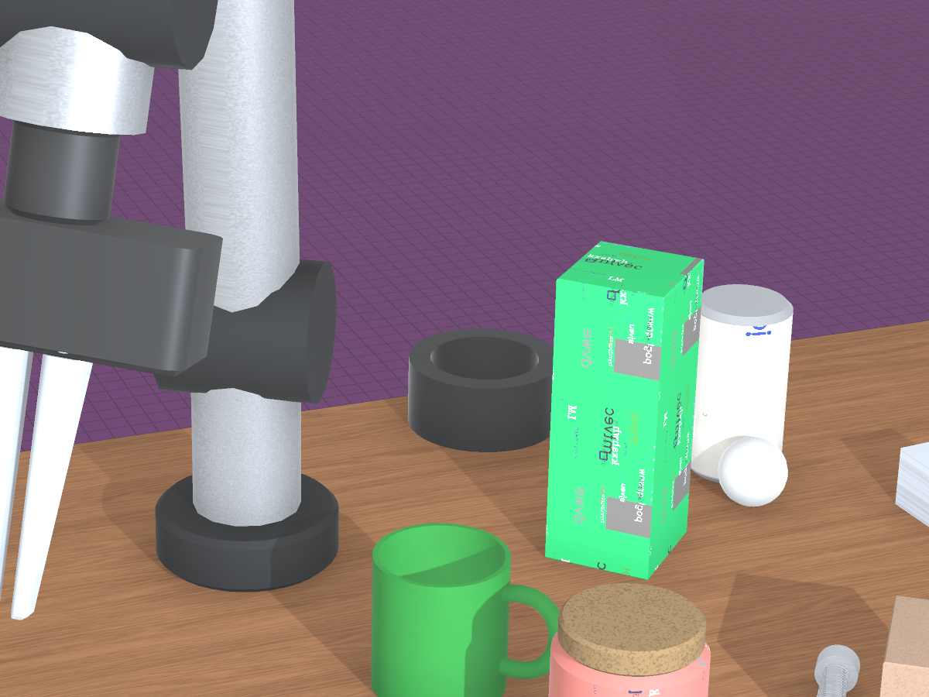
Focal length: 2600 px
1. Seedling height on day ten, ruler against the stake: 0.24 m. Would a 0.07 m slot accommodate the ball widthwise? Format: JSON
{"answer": true}
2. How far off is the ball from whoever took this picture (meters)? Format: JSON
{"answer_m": 1.69}
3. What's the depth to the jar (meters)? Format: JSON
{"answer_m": 1.33}
